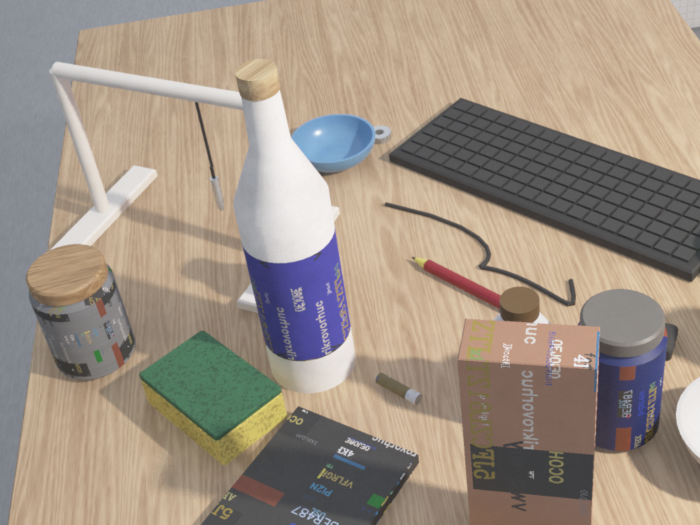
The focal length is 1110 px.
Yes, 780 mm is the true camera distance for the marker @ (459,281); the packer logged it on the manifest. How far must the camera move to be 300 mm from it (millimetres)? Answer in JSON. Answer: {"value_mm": 480}
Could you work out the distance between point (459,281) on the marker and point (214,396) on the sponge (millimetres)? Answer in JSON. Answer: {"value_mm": 196}
